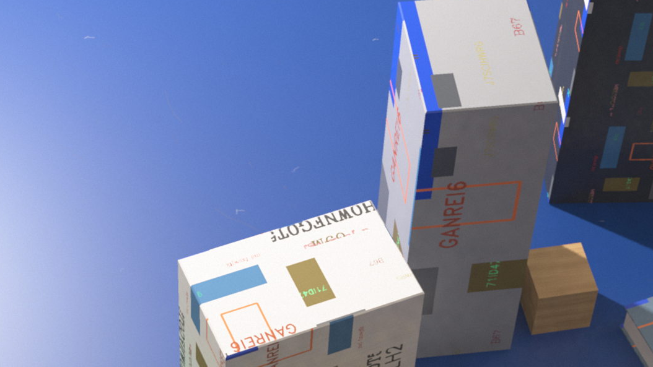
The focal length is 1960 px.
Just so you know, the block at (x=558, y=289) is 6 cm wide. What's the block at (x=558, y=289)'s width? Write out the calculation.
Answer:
Real size = 6.0 cm (given)
There's nothing to calculate: the width is 6.0 cm.
